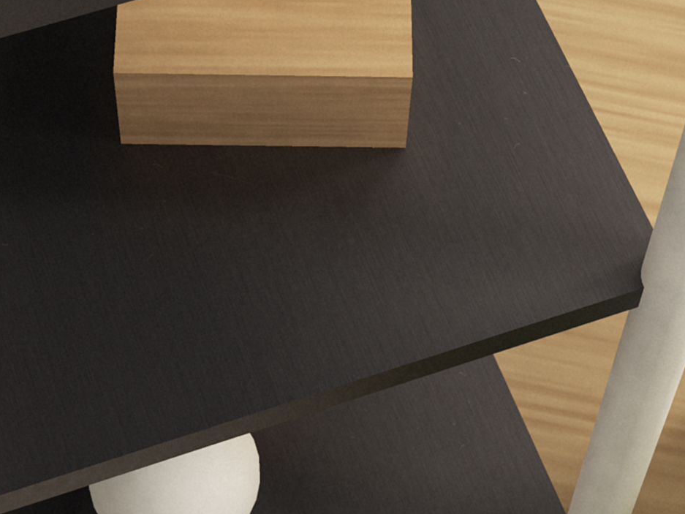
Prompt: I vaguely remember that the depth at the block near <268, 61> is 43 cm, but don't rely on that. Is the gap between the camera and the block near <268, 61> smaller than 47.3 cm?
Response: No

